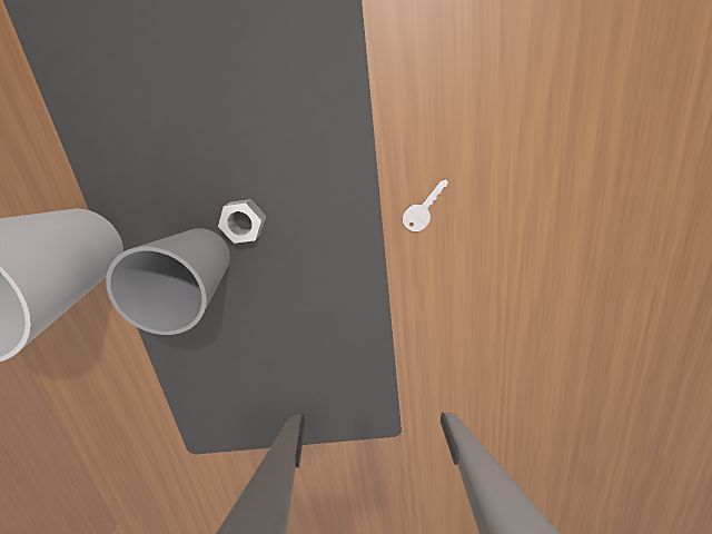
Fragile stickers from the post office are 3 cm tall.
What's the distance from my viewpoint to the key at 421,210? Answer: 30 cm
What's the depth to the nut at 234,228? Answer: 30 cm
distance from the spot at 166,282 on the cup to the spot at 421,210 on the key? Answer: 22.4 cm
